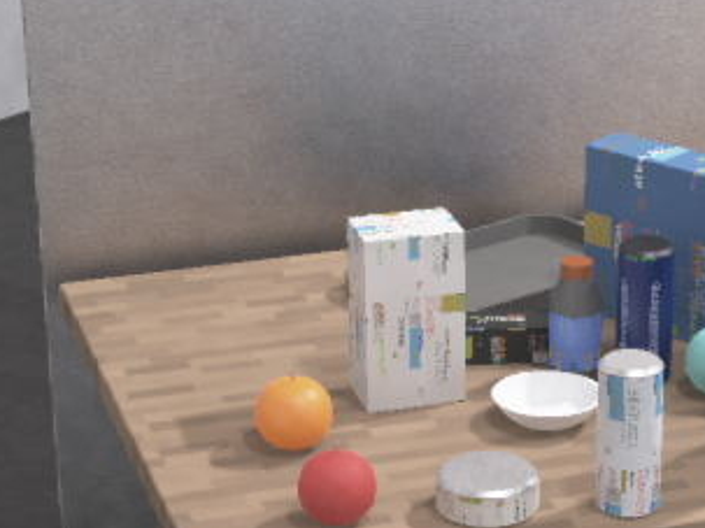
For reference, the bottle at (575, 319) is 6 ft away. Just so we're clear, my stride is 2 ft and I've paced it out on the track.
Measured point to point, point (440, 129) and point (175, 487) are 2 ft apart.
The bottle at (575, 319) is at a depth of 6 ft.
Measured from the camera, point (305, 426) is 6 ft away.
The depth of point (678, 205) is 6 ft.
